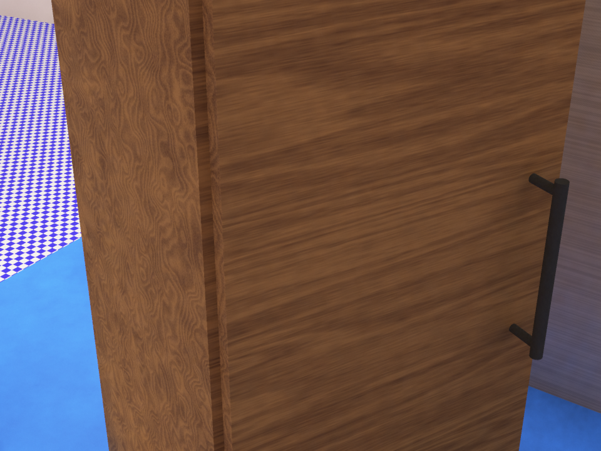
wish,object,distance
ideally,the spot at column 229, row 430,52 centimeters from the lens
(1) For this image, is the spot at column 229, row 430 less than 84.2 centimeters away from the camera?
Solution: Yes.
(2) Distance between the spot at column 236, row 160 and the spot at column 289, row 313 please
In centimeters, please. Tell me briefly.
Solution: Just about 13.1 centimeters.
